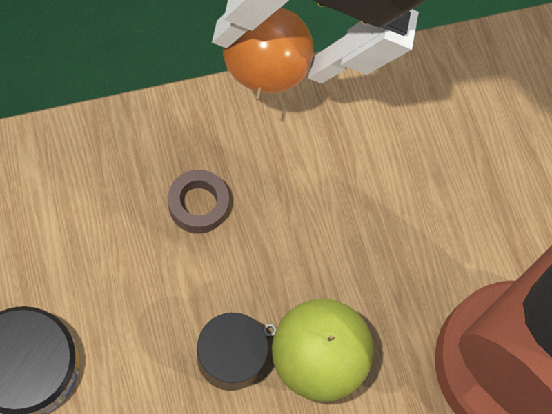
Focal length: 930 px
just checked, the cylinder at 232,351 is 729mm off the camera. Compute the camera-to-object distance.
729mm.

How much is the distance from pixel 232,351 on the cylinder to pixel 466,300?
Approx. 198mm.

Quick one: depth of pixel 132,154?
Approx. 822mm.

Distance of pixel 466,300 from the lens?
Approx. 767mm.

